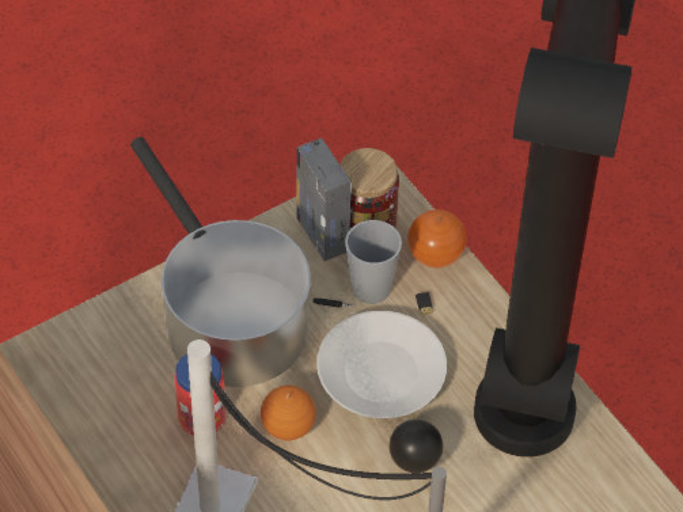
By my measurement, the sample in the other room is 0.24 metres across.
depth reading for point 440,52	4.4 metres
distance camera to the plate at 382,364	2.8 metres
